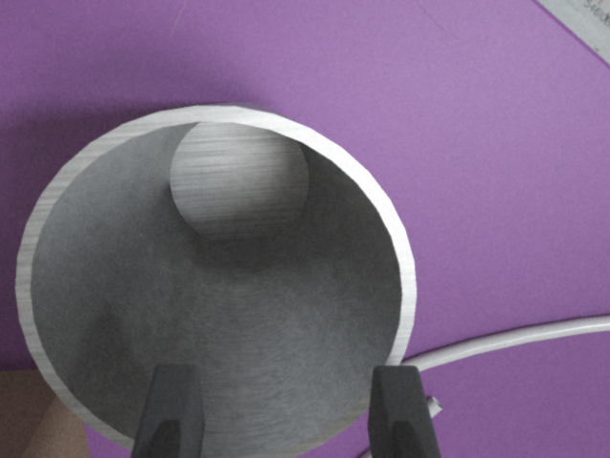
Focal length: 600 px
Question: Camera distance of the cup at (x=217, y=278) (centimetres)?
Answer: about 21.3 centimetres

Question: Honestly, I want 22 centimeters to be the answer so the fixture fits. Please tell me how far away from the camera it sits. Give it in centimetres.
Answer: about 21.3 centimetres

